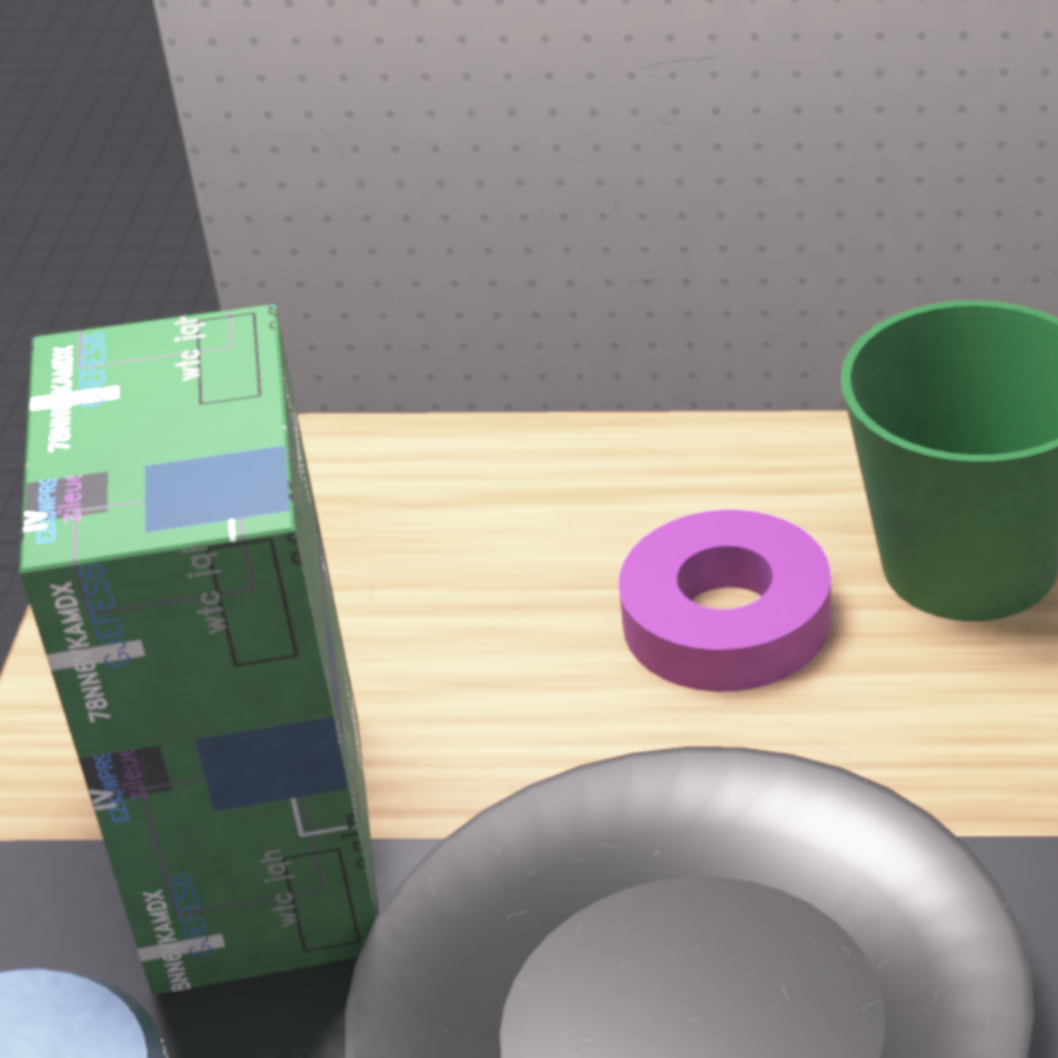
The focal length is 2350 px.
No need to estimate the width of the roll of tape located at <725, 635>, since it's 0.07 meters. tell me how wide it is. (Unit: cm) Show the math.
Real span ≈ 7.0 cm (given)
There's nothing to calculate: the width is 7.0 cm.
